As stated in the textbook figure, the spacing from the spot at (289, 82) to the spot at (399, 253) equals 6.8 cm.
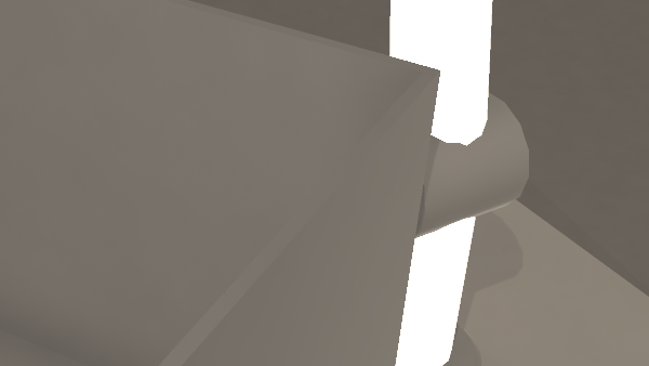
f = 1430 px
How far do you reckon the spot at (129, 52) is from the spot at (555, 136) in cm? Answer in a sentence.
The Euclidean distance from the spot at (129, 52) to the spot at (555, 136) measures 170.2 cm.
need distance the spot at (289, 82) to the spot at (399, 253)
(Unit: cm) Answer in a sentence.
A string stretched from the spot at (289, 82) to the spot at (399, 253) would measure 6.8 cm.
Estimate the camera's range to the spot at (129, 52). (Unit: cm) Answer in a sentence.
In camera coordinates, the spot at (129, 52) has a depth of 50.5 cm.
